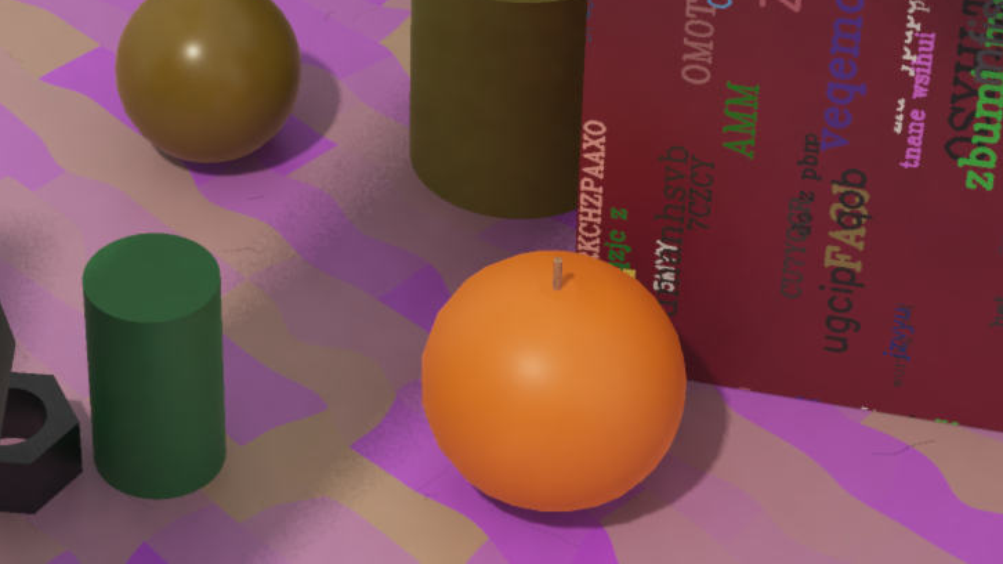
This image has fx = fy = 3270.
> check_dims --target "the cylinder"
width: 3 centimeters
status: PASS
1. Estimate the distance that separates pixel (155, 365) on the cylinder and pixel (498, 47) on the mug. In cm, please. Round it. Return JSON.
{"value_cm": 13}
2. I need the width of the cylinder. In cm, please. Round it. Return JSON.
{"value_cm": 3}
